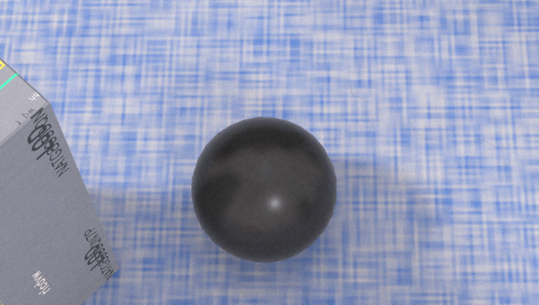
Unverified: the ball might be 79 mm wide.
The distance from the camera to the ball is 532 mm.
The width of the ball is 65 mm.
